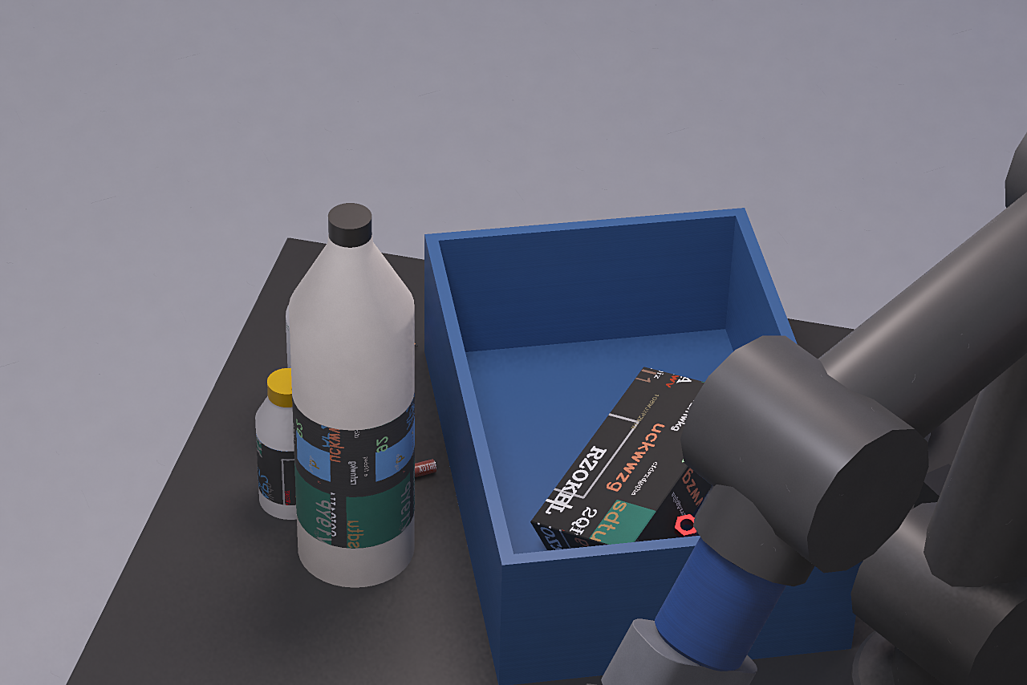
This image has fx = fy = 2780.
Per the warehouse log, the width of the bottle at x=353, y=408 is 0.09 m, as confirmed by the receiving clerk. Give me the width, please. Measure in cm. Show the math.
True size ≈ 9.0 cm (as stated)
There's nothing to calculate: the width is 9.0 cm.
